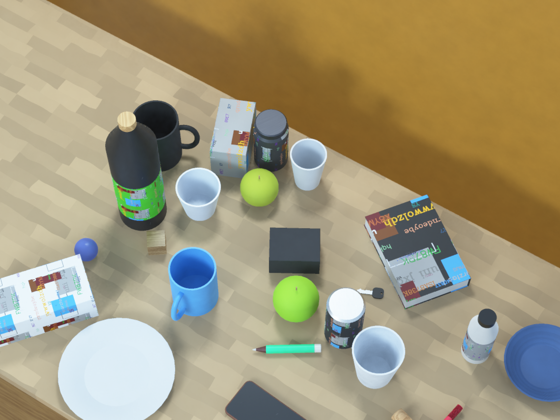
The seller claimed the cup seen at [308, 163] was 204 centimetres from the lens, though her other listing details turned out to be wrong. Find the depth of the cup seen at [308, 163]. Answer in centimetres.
240 centimetres
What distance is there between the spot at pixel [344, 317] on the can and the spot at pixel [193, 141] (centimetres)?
48 centimetres
